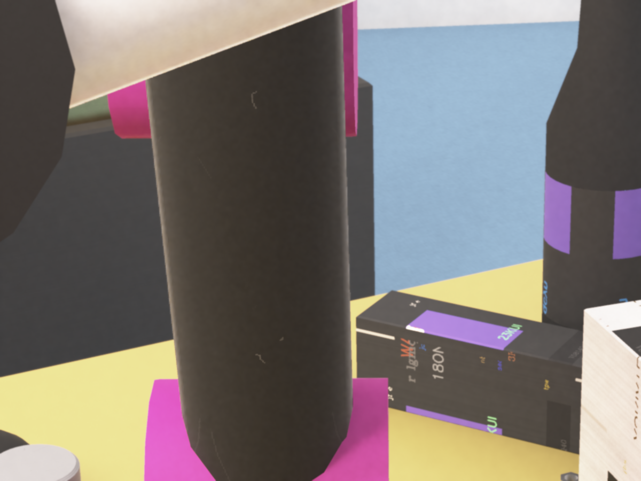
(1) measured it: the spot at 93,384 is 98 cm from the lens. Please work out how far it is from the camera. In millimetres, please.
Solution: 980 mm
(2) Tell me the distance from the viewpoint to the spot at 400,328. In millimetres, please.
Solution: approximately 930 mm
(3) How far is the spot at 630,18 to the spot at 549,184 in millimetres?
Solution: approximately 87 mm
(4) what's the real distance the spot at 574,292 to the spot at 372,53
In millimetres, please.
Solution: approximately 3000 mm
